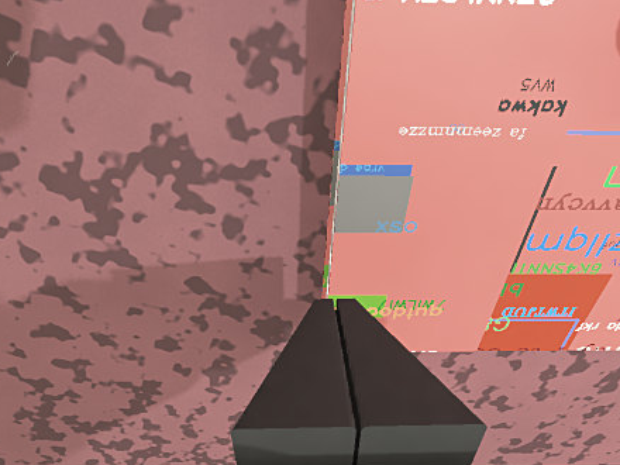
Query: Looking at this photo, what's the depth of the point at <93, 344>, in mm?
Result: 166 millimeters or so.
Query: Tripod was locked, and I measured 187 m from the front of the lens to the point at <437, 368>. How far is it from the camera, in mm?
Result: That 187 m doesn't fit this picture. I'd estimate 187 millimeters.
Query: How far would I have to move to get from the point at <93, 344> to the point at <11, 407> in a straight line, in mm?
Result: Roughly 63 millimeters.
